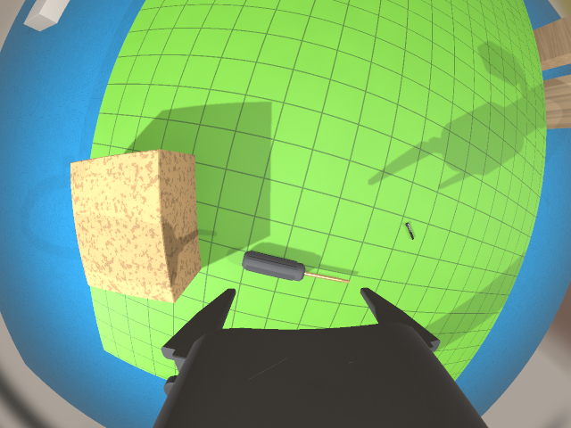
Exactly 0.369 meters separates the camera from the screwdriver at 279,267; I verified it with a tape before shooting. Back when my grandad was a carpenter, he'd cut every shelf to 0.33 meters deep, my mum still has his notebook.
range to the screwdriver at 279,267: 0.369 meters.
